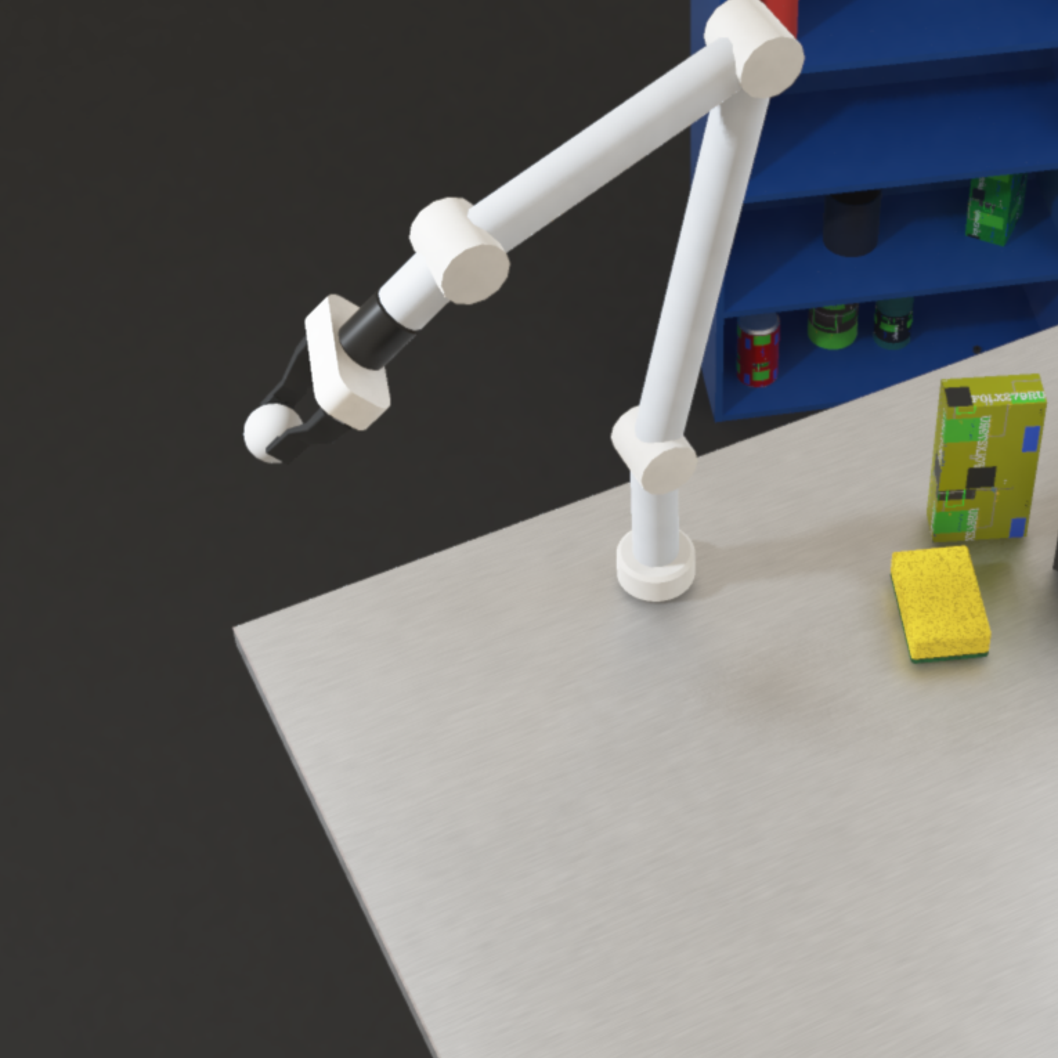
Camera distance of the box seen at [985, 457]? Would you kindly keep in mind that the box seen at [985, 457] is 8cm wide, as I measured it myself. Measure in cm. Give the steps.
Real span ≈ 8.0 cm, as given
Edges: (934, 452), (1036, 463)
Apparent span = √((1036 − 934)² + (463 − 452)²) = 103 px
Focal length ≈ 2320 px
Depth = focal length × real span ÷ apparent span = 2320 × 8.0 ÷ 103 = 180.2 cm
